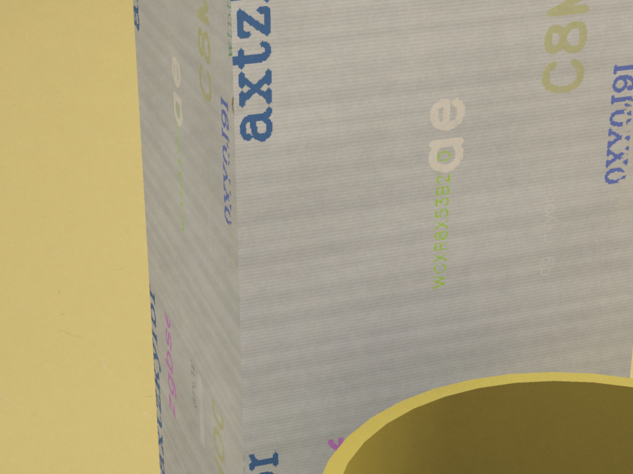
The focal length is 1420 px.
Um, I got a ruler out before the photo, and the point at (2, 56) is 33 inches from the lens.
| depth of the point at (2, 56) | 33 inches |
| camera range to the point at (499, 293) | 11 inches |
